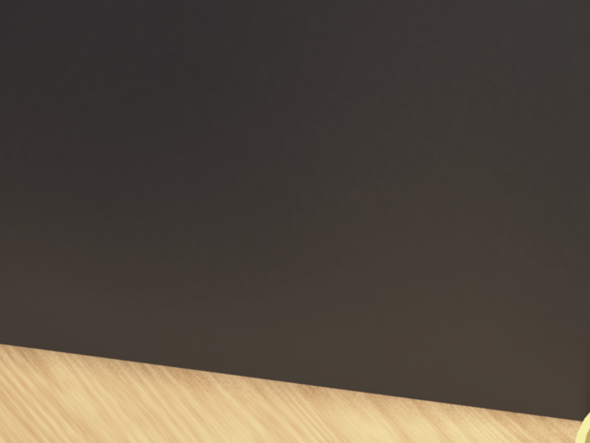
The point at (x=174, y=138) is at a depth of 96 centimeters.
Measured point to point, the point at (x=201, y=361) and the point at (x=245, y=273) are 5.2 centimeters apart.
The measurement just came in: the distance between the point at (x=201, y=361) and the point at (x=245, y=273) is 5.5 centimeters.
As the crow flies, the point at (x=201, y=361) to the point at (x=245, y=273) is 5.5 centimeters.
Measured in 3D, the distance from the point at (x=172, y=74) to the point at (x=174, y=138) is 3.1 centimeters.
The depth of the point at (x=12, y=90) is 102.2 centimeters.
